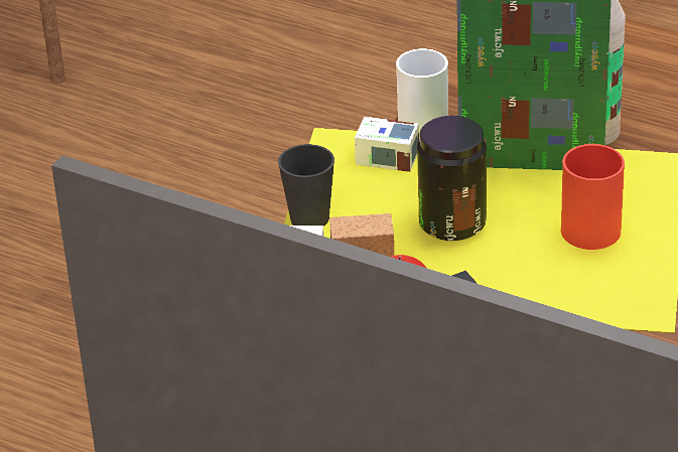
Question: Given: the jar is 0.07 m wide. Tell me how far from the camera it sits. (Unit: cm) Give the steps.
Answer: True span ≈ 7.0 cm (from the question)
Endpoints: (418, 178), (486, 178)
Apparent span = 486 − 418 = 68 px
Focal length ≈ 2160 px
Depth = focal length × true span / apparent span = 2160 × 7.0 / 68 = 222.4 cm
